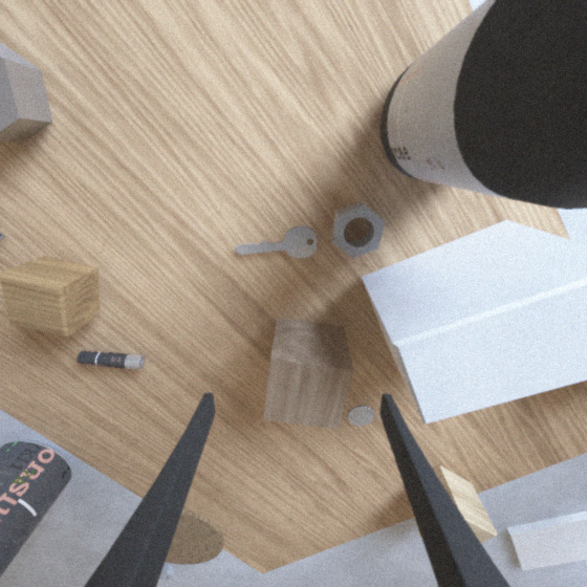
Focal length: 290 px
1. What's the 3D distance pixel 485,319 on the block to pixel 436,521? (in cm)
Roughly 7.3 centimetres
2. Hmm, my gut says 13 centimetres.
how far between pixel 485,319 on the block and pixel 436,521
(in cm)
Roughly 7.3 centimetres
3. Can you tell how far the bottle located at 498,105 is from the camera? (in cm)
Roughly 6.3 centimetres
